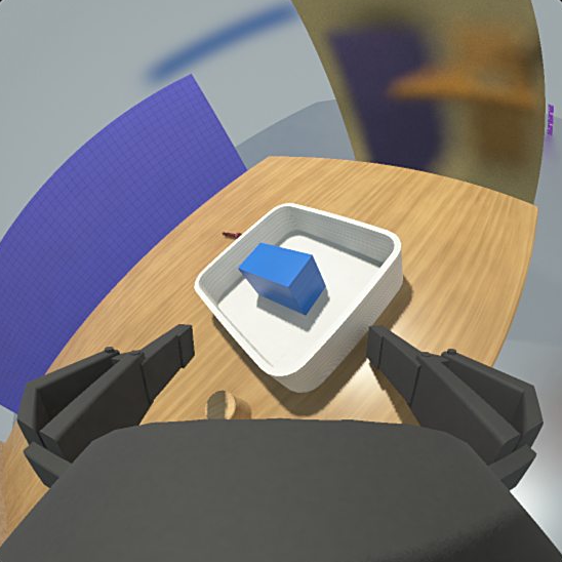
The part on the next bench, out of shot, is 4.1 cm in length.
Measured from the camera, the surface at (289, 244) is 25.7 cm away.
